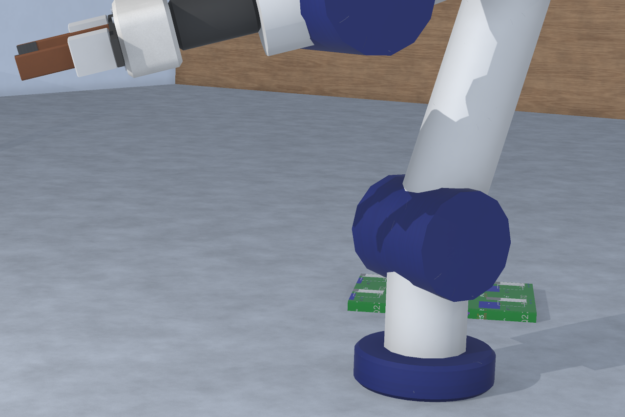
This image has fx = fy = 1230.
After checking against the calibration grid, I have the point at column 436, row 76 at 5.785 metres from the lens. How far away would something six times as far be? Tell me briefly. It works out to 34.71 metres.
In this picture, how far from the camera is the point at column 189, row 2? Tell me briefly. The point at column 189, row 2 sits 1.257 metres from the camera.
